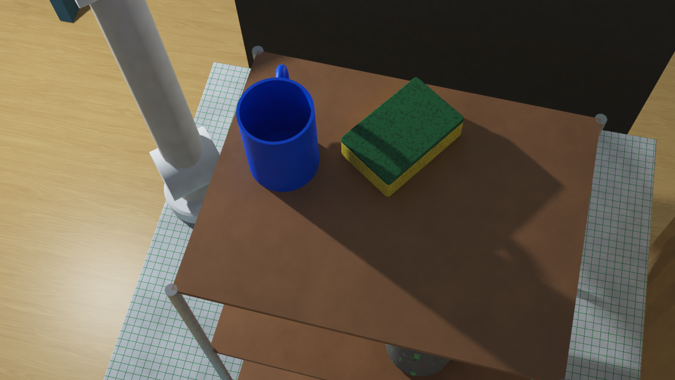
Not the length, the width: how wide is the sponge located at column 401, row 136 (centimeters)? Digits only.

7.5

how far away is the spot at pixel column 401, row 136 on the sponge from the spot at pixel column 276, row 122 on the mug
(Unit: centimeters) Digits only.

13

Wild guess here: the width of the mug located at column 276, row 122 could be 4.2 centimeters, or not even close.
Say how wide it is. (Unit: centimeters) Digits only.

7.1

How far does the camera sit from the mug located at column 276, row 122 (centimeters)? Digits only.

85.1

